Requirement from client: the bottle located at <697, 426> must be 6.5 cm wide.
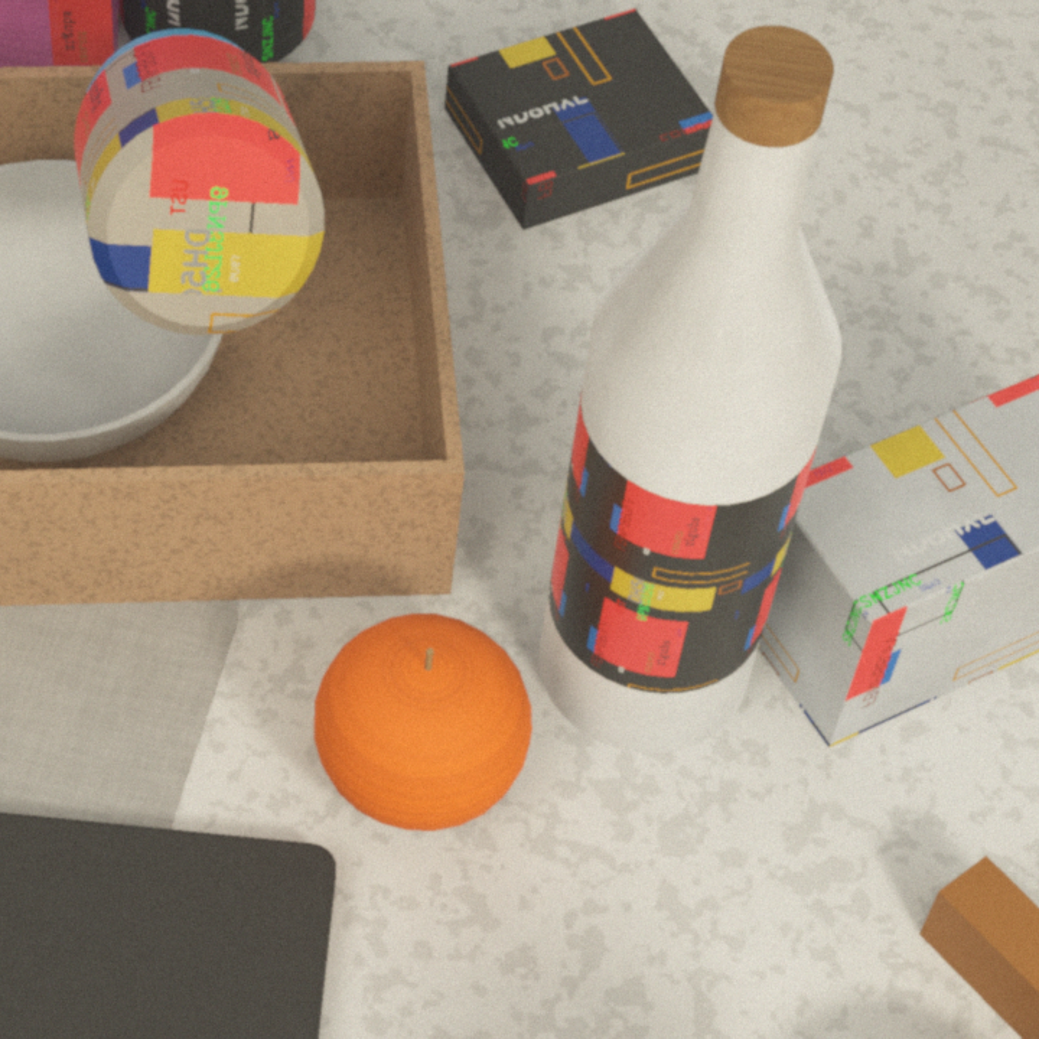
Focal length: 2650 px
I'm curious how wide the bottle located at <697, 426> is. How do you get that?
Depth ≈ 80.7 cm
Endpoints: (587, 354), (823, 421)
Span in the image = √((823 − 587)² + (421 − 354)²) = 245 px
Real span = depth × span in the image ÷ focal length = 80.7 × 245 ÷ 2650 = 7.5 cm
